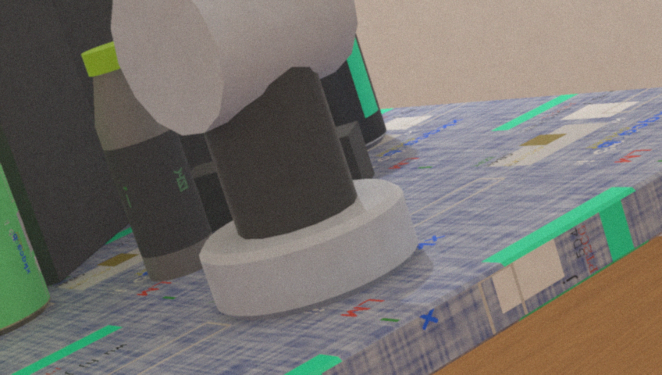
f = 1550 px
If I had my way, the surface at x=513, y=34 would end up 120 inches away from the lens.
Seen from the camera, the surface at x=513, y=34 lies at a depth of 140 inches.
